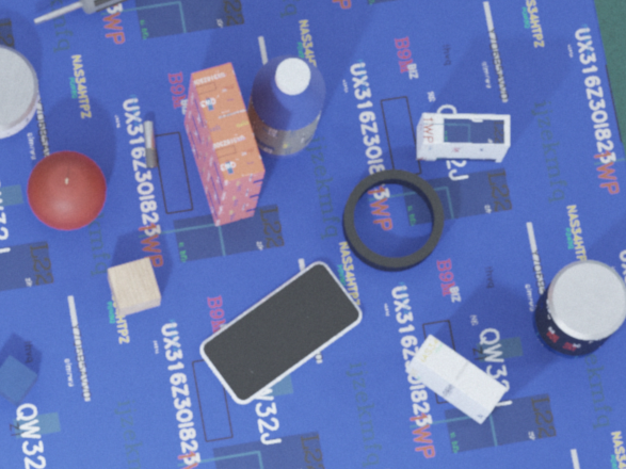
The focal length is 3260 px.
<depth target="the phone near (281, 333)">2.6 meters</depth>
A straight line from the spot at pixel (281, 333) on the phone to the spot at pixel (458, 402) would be 0.15 meters long.
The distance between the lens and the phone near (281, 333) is 2.6 meters.
